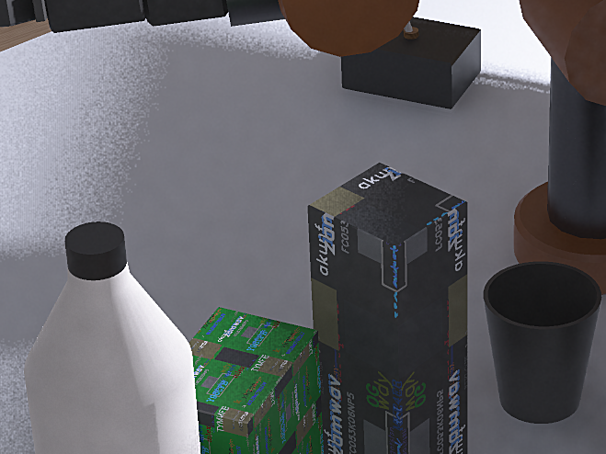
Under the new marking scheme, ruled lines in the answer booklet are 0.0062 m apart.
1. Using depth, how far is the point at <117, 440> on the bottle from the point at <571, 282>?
0.444 m
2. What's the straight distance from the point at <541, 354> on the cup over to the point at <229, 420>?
0.281 m
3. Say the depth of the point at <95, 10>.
1.373 m
